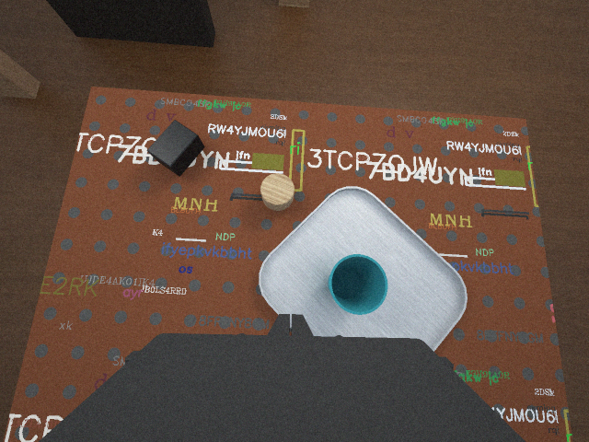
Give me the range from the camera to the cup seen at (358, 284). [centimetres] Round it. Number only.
40

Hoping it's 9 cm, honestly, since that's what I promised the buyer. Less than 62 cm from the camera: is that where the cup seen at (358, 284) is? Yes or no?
Yes

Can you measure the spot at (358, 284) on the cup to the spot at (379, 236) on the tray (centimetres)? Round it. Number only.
8

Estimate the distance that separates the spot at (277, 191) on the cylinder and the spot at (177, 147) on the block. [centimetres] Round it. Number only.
16

